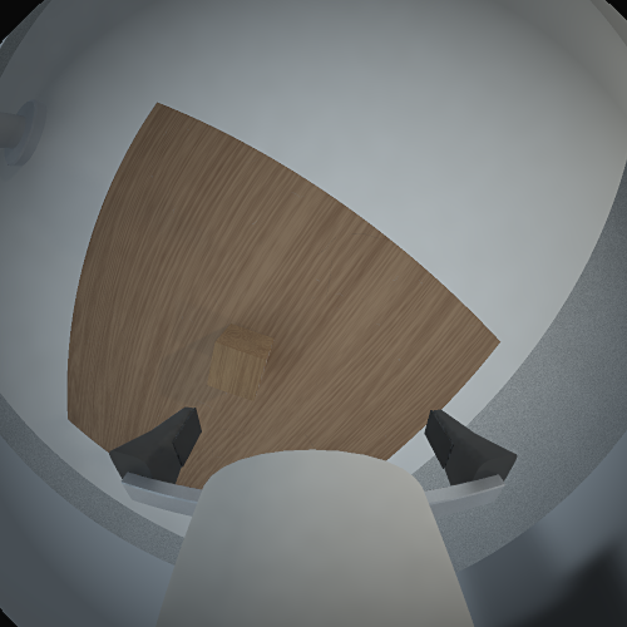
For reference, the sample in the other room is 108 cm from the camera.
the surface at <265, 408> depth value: 25 cm
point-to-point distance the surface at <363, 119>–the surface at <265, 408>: 27 cm
